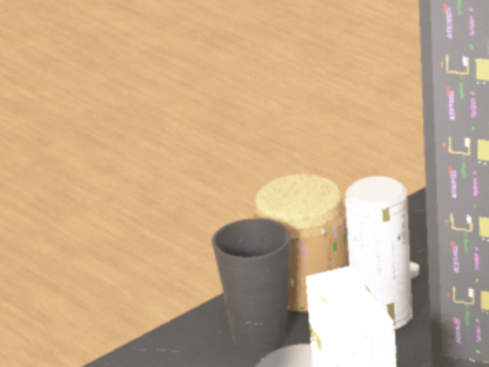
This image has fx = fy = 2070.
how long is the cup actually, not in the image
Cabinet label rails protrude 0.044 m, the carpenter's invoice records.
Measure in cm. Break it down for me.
Distance ≈ 181.5 cm
Edges: (251, 218), (251, 351)
Apparent size = 351 - 218 = 133 px
Real size = distance * apparent size / focal length = 181.5 * 133 / 2070 = 11.7 cm
